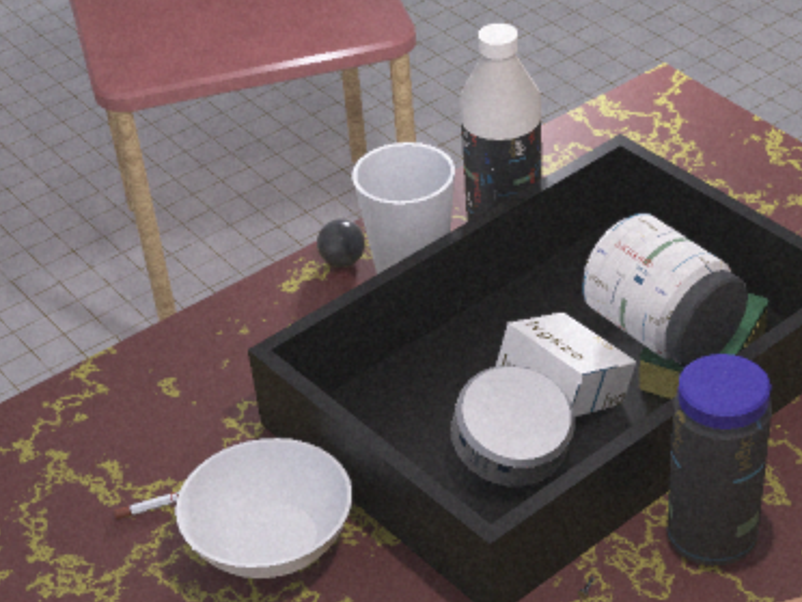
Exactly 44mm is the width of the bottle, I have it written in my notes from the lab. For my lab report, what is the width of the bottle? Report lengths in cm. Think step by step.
Actual size = 4.4 cm (your figure)
No estimate is needed, so the answer is 4.4 cm.
